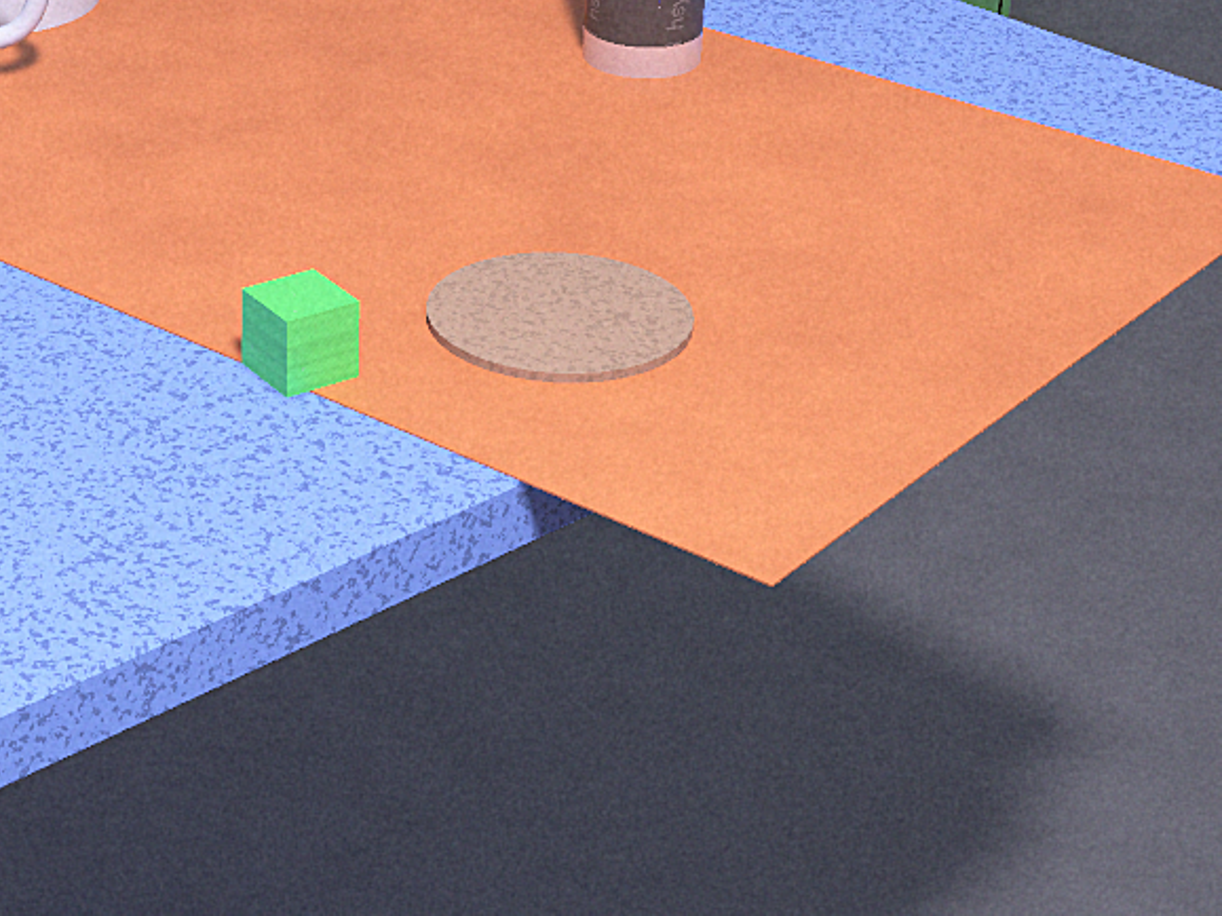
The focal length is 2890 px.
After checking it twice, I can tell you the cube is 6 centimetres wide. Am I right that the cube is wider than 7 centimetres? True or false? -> false
